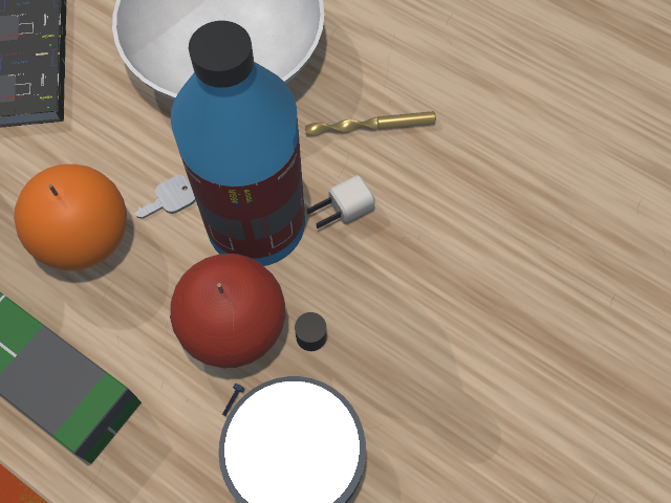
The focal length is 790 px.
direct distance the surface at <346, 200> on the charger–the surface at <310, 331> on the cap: 9.5cm
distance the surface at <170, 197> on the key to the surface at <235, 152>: 15.8cm
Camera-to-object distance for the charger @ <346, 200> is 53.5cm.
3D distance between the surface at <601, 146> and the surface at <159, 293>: 33.1cm
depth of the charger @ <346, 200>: 53.5cm
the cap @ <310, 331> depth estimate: 49.8cm
